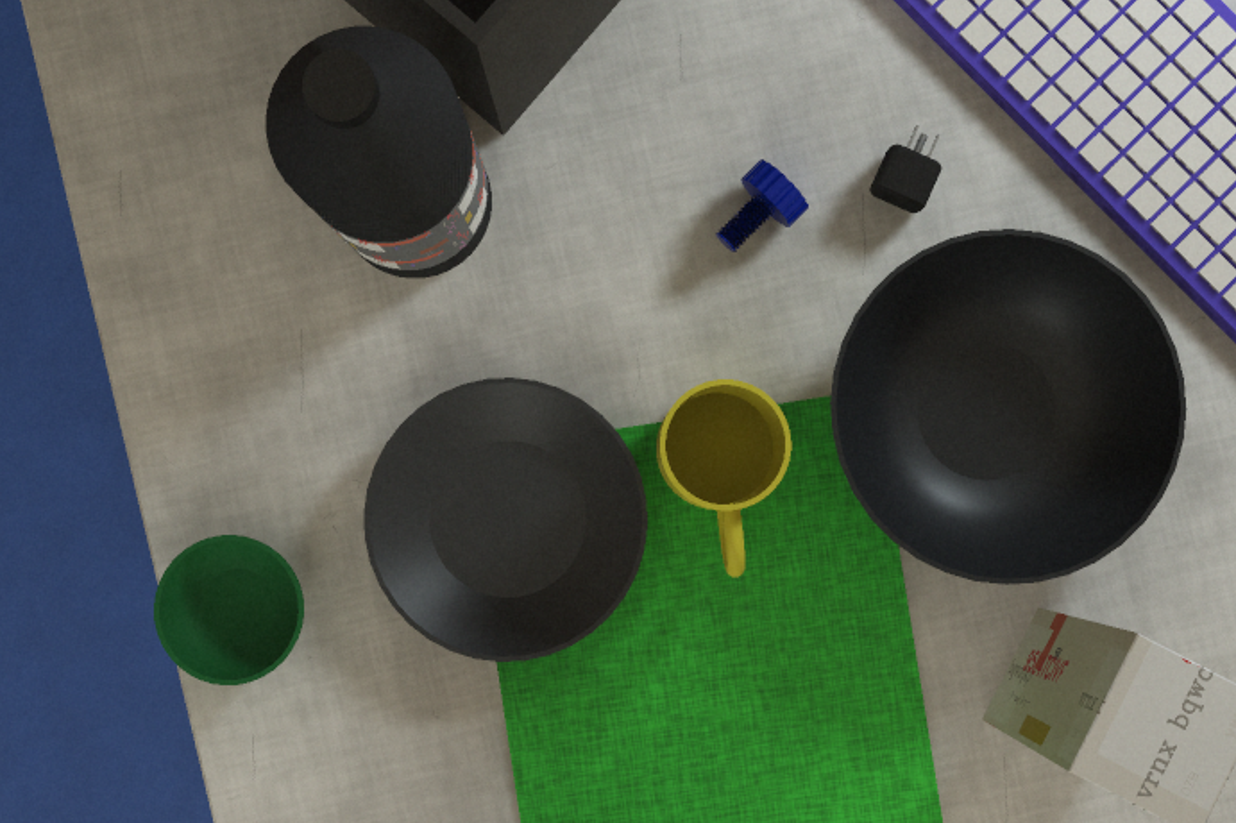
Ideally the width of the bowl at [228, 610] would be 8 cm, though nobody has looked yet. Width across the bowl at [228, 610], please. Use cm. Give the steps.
Distance ≈ 107.0 cm
Endpoints: (154, 610), (303, 610)
Span in pixels = 303 - 154 = 149 px
Focal length ≈ 1920 px
True span = distance · span in pixels / focal length = 107.0 · 149 / 1920 = 8.3 cm
